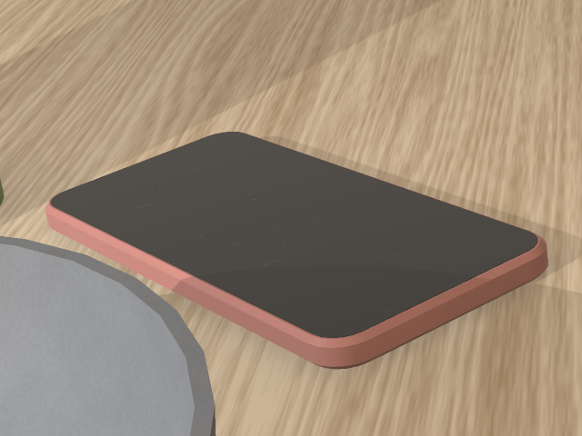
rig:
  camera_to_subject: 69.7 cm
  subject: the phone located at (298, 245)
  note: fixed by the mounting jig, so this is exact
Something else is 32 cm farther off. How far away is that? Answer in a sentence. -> It works out to 101.7 cm.
